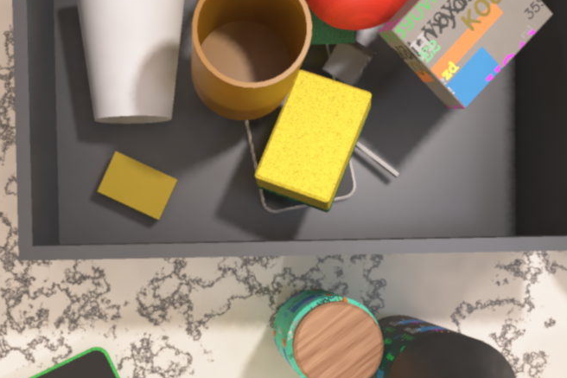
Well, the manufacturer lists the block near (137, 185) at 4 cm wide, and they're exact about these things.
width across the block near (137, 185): 4 cm.
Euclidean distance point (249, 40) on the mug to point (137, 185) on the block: 17 cm.
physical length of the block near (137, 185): 6 cm.
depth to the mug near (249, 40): 94 cm.
